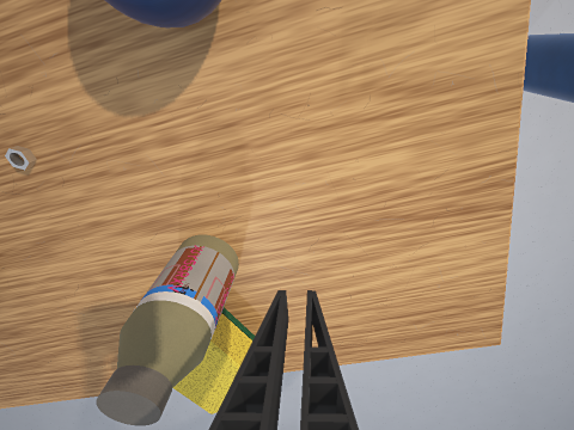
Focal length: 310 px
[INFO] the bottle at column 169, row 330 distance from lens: 16.6 centimetres
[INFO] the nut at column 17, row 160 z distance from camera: 22.5 centimetres
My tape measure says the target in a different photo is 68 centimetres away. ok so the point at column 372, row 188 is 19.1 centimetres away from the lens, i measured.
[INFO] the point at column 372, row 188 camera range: 19.1 centimetres
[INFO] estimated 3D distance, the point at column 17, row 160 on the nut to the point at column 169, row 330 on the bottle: 14.9 centimetres
